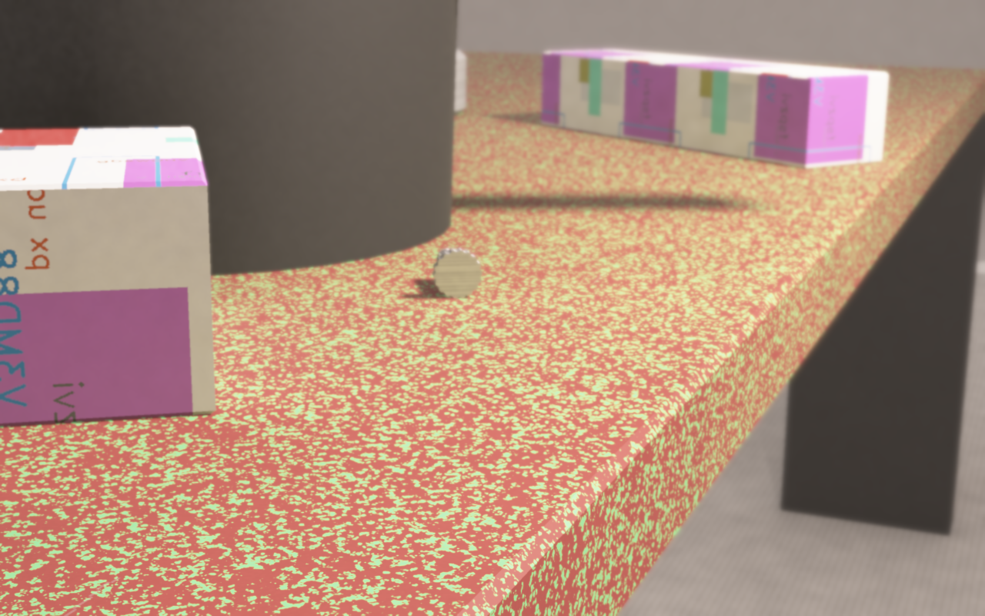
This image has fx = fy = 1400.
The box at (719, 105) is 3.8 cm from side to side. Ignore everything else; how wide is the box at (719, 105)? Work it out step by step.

True size ~ 3.8 cm (given)
There's nothing to calculate: the width is 3.8 cm.
